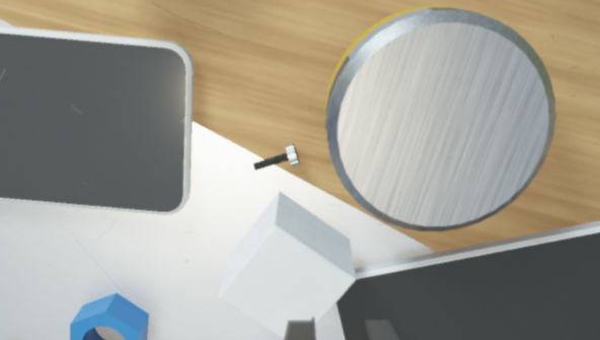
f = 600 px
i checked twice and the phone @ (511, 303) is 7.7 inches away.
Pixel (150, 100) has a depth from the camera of 6.9 inches.
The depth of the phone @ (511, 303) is 7.7 inches.
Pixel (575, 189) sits 7.5 inches from the camera.
